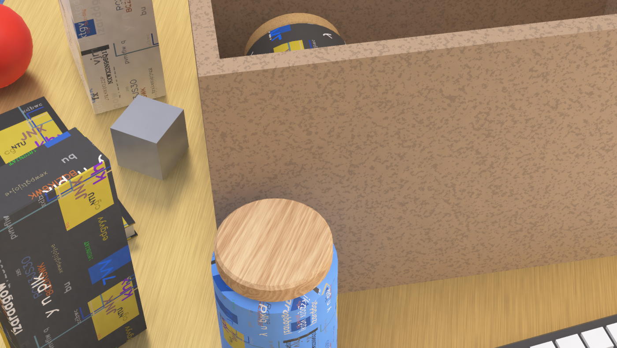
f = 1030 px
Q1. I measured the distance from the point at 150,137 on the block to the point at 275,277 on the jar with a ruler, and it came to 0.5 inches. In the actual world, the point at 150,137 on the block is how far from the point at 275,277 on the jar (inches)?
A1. I think there's been a mix-up: it looks like 9.6 inches, not 0.5 inches.

